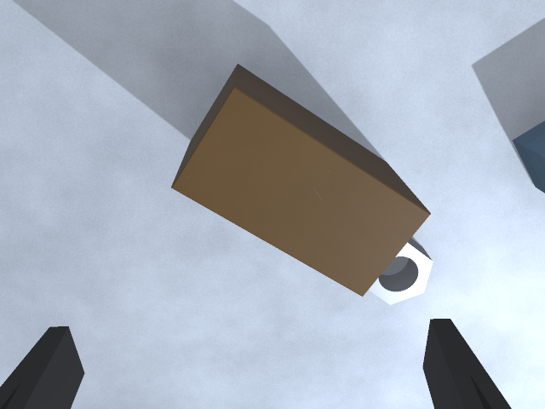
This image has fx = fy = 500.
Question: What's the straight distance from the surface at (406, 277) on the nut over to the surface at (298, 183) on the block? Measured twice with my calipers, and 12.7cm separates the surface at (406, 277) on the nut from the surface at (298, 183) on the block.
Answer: The straight-line distance between the surface at (406, 277) on the nut and the surface at (298, 183) on the block is 12.7cm.

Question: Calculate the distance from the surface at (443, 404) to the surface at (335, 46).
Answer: A string stretched from the surface at (443, 404) to the surface at (335, 46) would measure 19.1cm.

